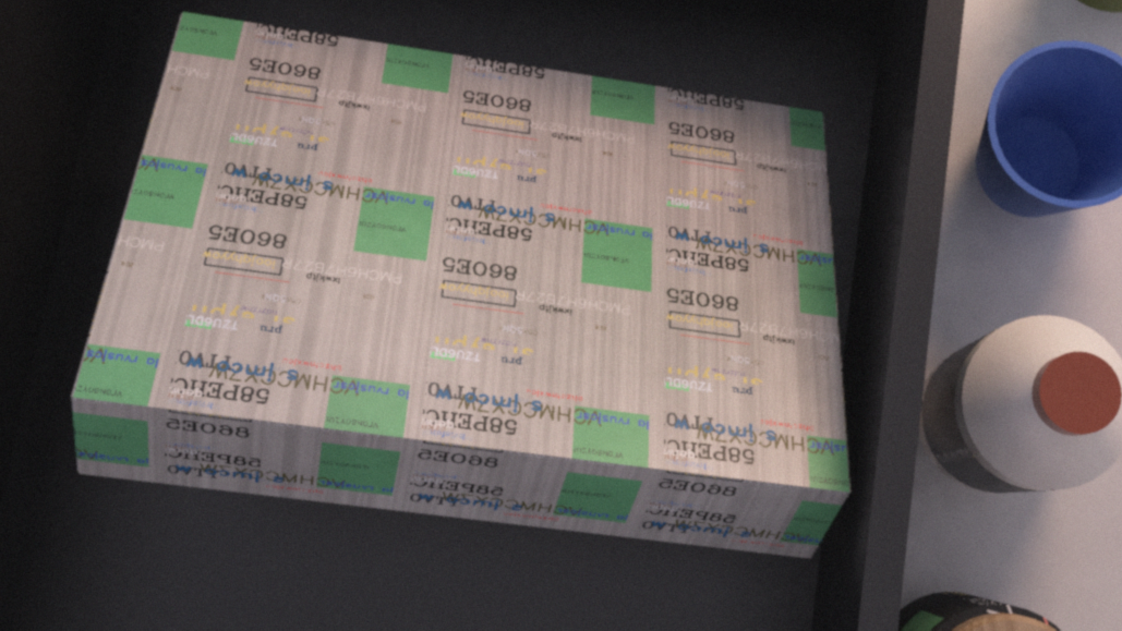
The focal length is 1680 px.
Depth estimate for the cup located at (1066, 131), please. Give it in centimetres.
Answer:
79.9 cm
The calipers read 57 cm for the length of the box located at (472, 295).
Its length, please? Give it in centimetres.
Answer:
57 cm
